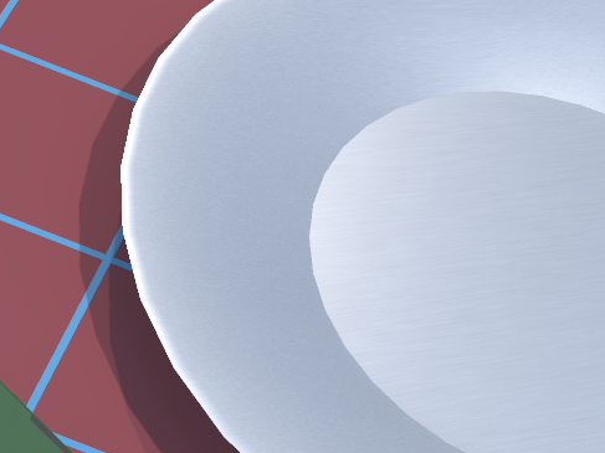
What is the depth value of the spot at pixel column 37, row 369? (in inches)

17.3 in.

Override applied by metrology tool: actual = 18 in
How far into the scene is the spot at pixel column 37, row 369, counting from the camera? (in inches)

18 in.

